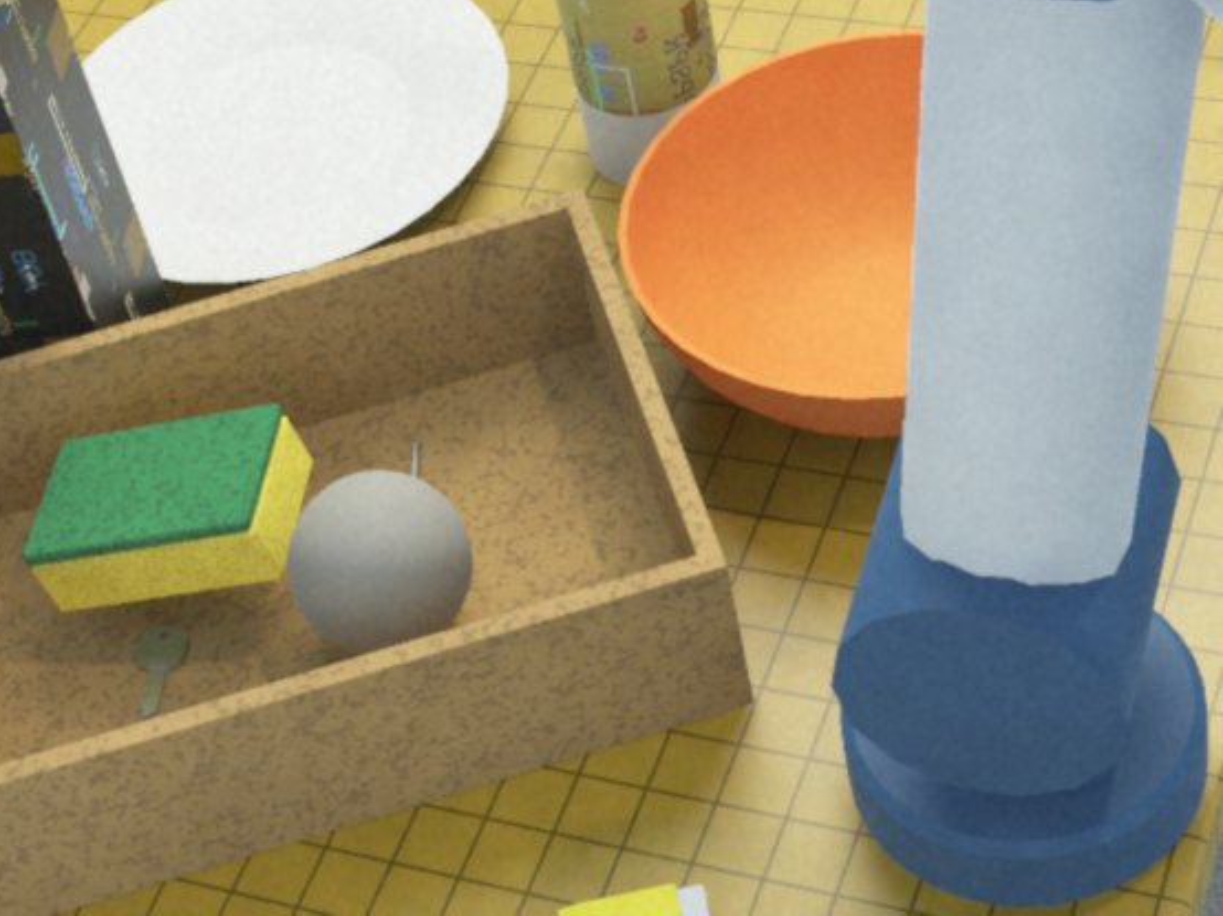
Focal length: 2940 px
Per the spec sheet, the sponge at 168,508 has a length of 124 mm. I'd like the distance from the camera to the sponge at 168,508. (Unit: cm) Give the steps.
Actual size = 12.4 cm (given)
Opposite edges: (32, 531), (304, 486)
Apparent size = √((304 − 32)² + (531 − 486)²) = 276 px
Depth = focal length × actual size / apparent size = 2940 × 12.4 / 276 = 132.1 cm
